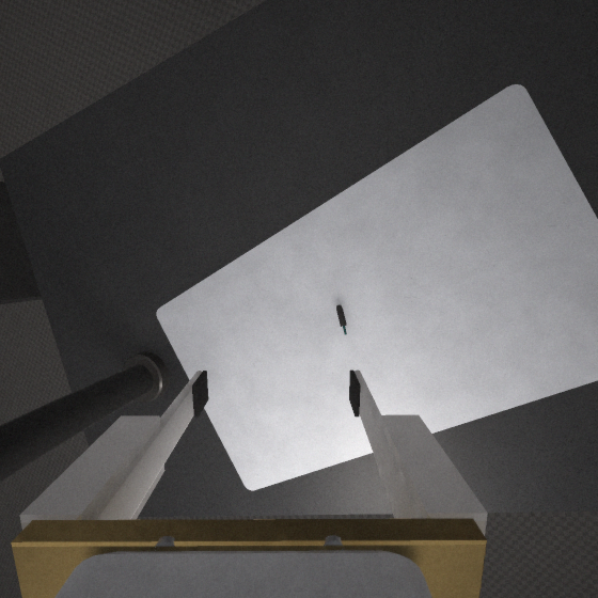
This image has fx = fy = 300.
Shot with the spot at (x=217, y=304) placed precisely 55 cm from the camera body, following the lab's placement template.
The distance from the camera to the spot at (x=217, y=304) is 55 cm.
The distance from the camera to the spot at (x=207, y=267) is 54.7 cm.
